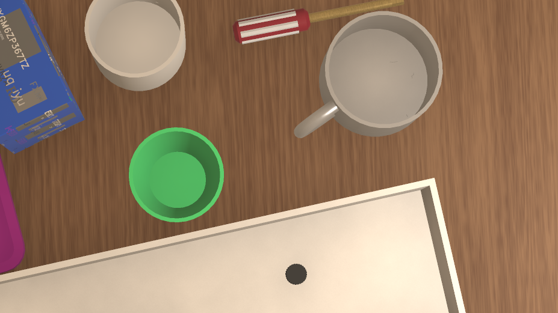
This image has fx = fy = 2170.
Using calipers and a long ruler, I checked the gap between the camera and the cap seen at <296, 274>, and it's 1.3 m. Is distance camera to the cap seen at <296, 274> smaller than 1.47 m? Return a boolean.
True
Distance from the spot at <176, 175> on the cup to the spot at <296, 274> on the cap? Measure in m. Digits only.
0.09
